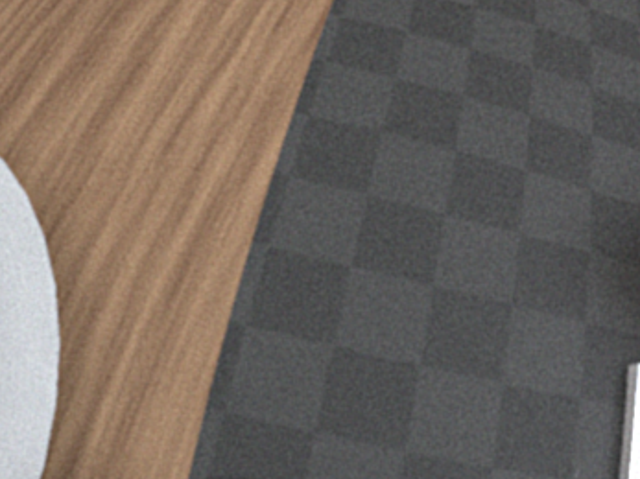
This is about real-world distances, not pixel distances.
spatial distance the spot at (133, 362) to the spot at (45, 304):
3.1 centimetres
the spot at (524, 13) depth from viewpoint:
25.5 centimetres
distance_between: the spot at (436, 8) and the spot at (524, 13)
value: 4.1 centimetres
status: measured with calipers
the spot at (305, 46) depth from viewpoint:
23.6 centimetres
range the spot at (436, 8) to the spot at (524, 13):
4.1 centimetres
